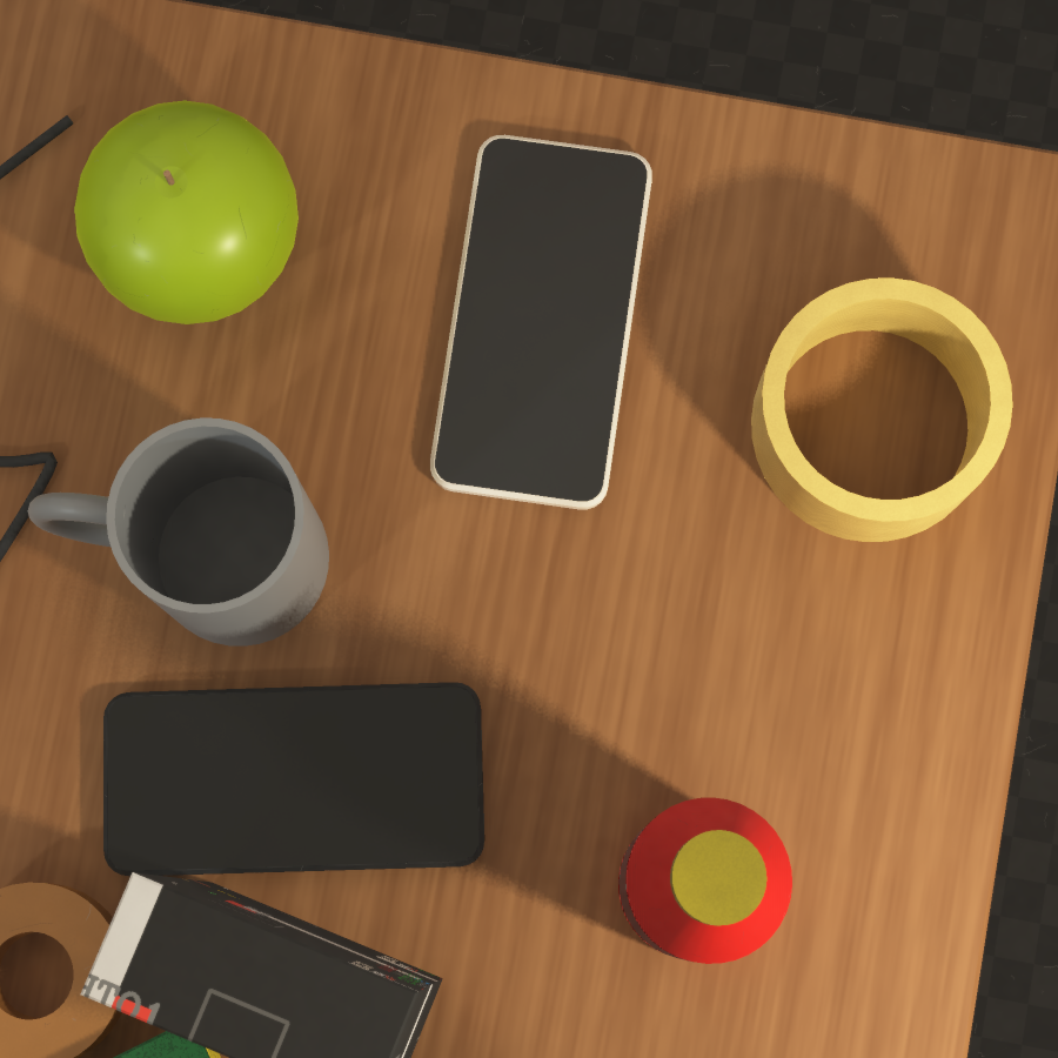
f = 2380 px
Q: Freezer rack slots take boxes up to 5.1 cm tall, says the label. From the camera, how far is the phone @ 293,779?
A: roughly 89.9 cm
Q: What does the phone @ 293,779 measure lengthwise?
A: roughly 14.3 cm
